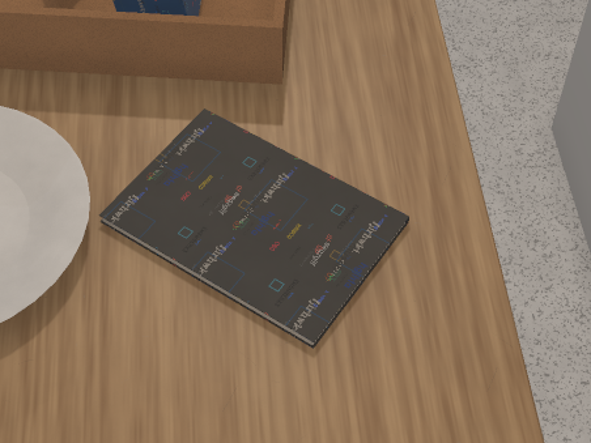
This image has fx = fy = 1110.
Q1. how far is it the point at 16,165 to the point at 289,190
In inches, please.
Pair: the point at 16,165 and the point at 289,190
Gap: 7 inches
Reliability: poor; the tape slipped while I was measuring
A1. Approximately 9.6 inches.

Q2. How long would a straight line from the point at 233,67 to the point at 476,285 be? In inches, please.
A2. Approximately 12.3 inches.

